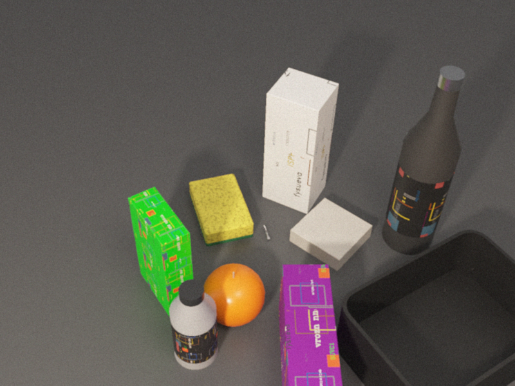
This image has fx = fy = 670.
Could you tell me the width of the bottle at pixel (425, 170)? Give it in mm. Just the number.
73
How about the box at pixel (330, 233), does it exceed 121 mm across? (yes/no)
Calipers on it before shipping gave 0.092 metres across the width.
No.
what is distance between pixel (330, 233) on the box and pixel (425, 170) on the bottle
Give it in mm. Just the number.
182
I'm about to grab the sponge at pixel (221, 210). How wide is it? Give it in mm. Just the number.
76
